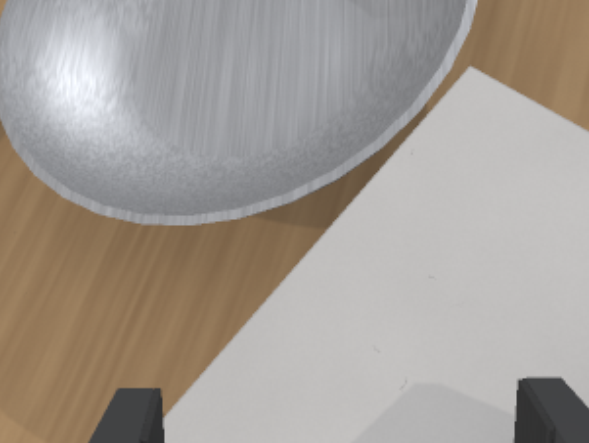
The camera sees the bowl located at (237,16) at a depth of 27.9 cm.
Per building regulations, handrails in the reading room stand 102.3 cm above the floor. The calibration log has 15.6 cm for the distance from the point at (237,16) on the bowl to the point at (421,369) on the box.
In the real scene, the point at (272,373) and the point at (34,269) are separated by 12.3 cm, point to point.
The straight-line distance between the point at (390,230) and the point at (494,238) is 2.1 cm.
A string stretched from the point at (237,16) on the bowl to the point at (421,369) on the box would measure 15.6 cm.
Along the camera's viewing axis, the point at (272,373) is 15.3 cm out.
